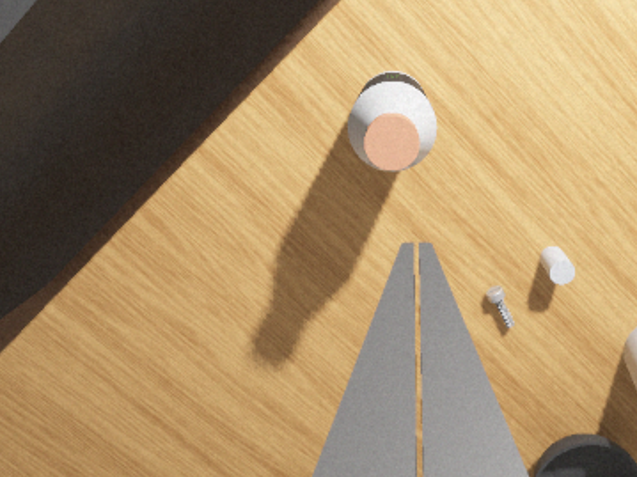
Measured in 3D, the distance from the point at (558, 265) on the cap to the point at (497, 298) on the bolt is 6 cm.
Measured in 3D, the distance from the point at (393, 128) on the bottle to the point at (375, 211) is 18 cm.
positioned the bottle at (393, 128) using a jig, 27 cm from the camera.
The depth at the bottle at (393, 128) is 27 cm.
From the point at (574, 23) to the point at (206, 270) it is 35 cm.
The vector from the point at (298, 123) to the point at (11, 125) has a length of 19 cm.
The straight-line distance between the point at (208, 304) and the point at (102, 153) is 28 cm.
